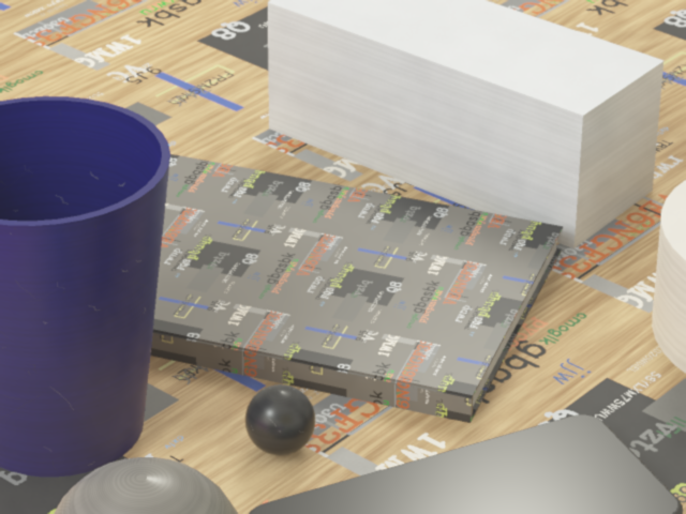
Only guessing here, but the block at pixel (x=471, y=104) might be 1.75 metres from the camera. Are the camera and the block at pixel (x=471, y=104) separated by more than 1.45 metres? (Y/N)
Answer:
N.
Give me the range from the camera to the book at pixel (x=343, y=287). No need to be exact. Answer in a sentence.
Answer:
It's 0.95 metres away.
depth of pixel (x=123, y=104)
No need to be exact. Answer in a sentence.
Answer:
Its depth is about 1.1 metres.
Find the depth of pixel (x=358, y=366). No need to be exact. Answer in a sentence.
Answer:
That's 0.9 metres.
